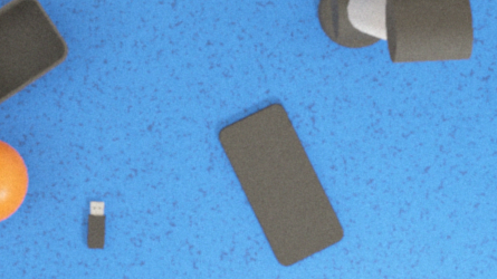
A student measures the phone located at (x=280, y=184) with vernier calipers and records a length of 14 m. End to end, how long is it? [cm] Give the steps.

14 m can't be right, so I'll go by the picture.
Distance from the camera ≈ 187.9 cm
Edges: (248, 116), (314, 254)
Span in pixels = √((314 - 248)² + (254 - 116)²) = 153 px
Focal length ≈ 2000 px
Real span = distance from the camera · span in pixels / focal length = 187.9 · 153 / 2000 = 14.4 cm
